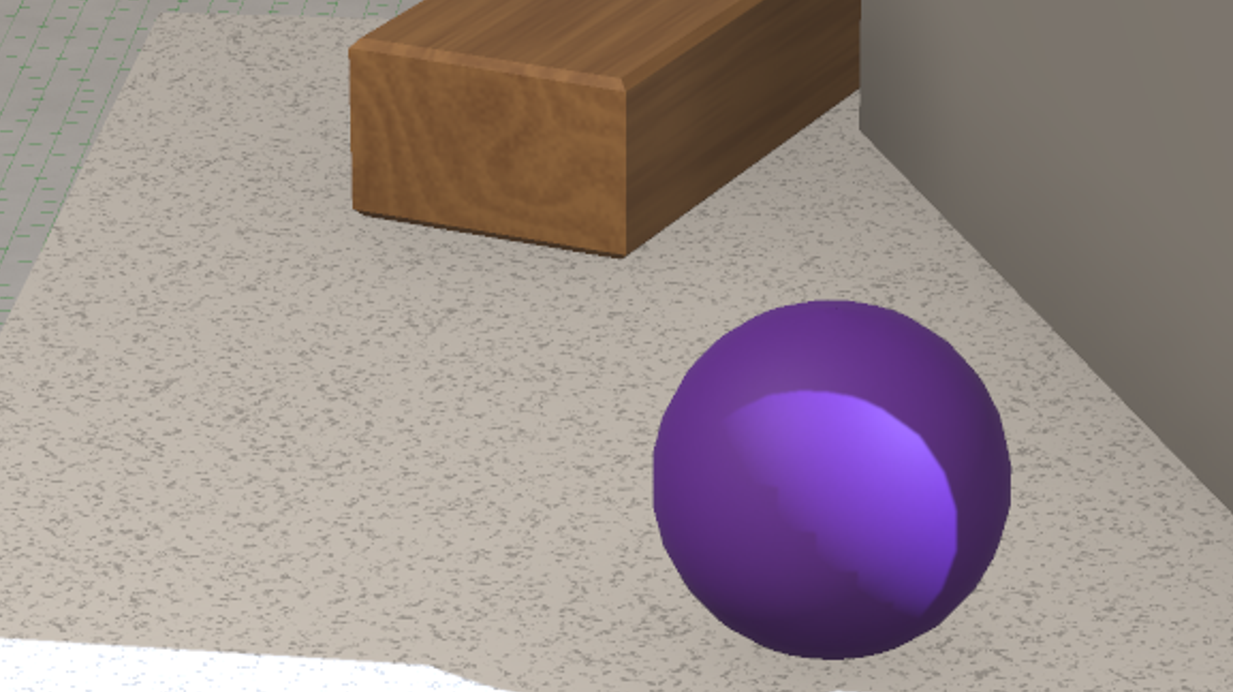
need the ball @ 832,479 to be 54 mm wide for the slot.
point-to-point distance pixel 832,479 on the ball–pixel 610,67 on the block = 175 mm
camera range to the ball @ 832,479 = 776 mm
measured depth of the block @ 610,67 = 933 mm
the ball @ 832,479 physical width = 46 mm
